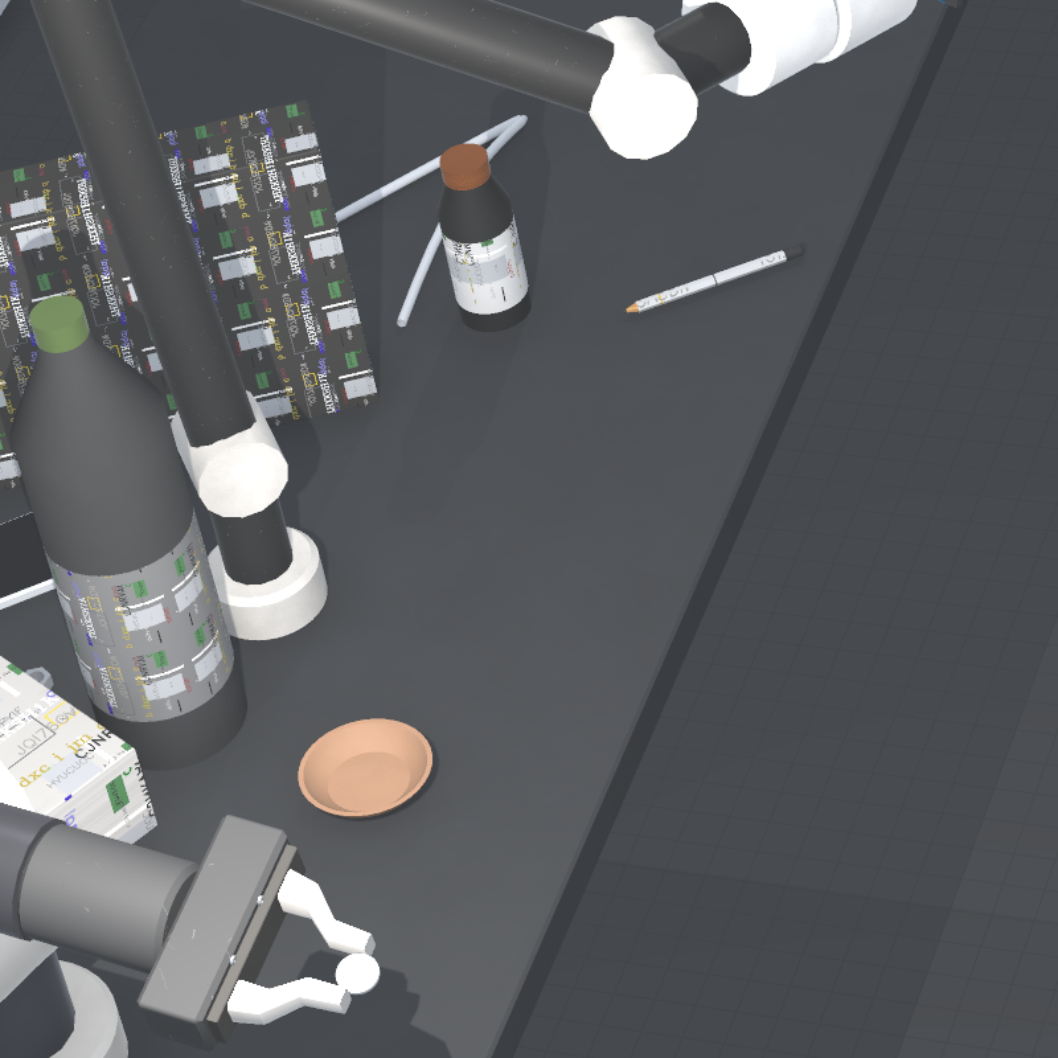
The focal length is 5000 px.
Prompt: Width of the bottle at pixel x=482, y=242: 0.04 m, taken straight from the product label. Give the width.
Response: The span of the bottle at pixel x=482, y=242 from edge to edge is 0.04 m.

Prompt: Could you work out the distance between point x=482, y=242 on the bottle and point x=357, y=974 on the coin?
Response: The direct distance between point x=482, y=242 on the bottle and point x=357, y=974 on the coin works out to 0.7 m.

